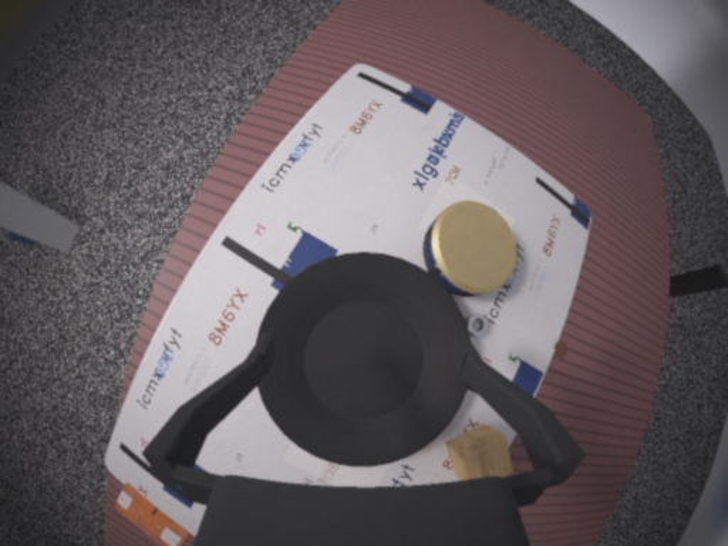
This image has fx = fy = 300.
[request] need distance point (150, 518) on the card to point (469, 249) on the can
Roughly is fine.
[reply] about 0.43 m
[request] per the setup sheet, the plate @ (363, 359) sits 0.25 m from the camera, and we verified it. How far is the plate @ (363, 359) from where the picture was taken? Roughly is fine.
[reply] 0.25 m
